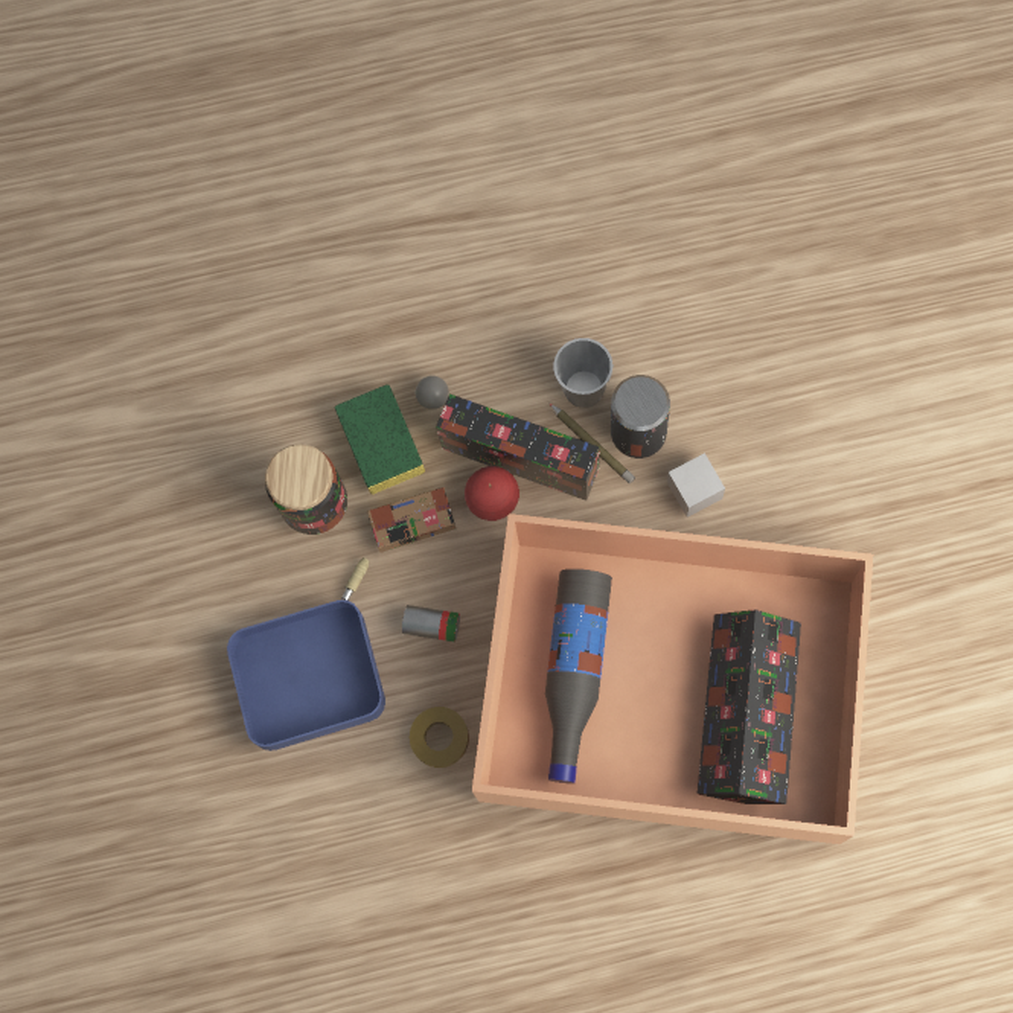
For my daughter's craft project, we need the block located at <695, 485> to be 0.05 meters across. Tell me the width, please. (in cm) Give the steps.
Depth ≈ 211.0 cm
Edge pixels: (675, 497), (715, 474)
Apparent span = √((715 − 675)² + (497 − 474)²) = 46 px
Focal length ≈ 1850 px
Physical span = depth × apparent span ÷ focal length = 211.0 × 46 ÷ 1850 = 5.2 cm
